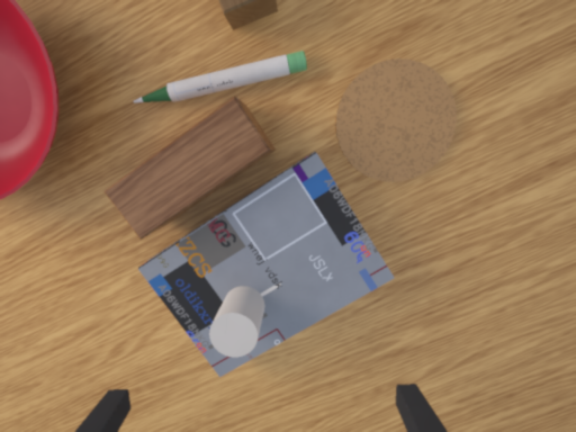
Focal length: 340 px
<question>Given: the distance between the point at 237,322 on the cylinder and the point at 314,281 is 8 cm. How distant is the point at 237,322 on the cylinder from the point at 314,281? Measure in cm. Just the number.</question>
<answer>8</answer>
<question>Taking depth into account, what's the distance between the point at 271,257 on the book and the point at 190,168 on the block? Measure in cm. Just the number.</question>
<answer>10</answer>
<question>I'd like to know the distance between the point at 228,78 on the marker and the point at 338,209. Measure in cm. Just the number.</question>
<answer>15</answer>
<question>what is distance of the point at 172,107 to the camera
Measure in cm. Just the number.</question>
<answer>32</answer>
